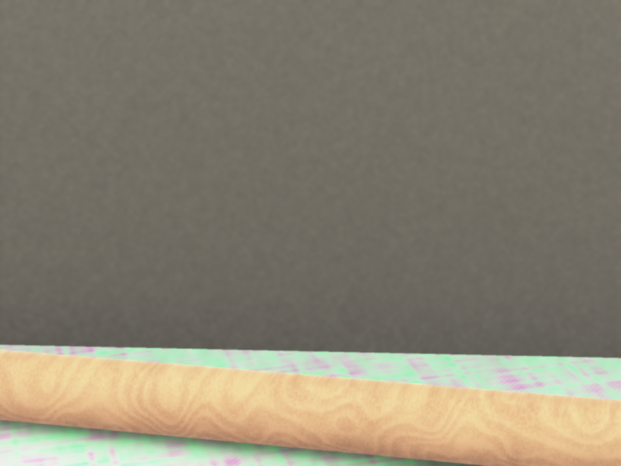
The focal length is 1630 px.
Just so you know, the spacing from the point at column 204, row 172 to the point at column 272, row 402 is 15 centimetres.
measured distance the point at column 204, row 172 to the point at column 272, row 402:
15 centimetres
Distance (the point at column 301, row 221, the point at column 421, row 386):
14 centimetres
